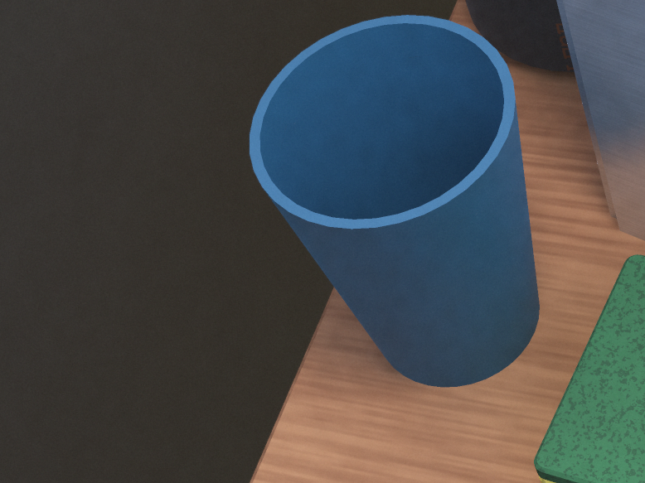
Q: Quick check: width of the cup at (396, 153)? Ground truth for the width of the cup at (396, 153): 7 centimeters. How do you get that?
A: Real span ≈ 7.0 cm (your figure)
Answer: 7.0 cm
